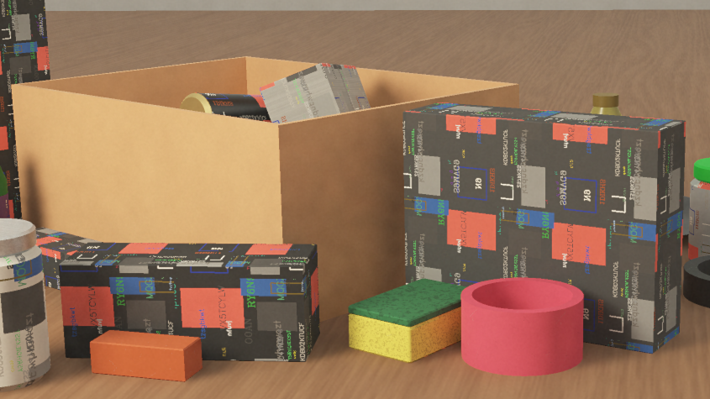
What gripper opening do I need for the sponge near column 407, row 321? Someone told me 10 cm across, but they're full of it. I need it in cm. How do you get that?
Depth: about 101.9 cm
Edges: (349, 345), (460, 304)
Size in pixels = sqrt((460 - 349)^2 + (345 - 304)^2) = 118 px
Focal length: about 1310 px
Physical size = depth * size in pixels / focal length = 101.9 * 118 / 1310 = 9.2 cm
